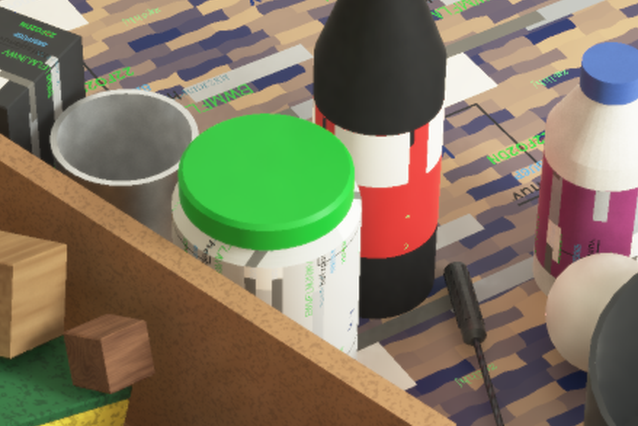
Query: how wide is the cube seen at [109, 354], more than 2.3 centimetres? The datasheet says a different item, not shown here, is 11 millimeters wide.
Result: yep
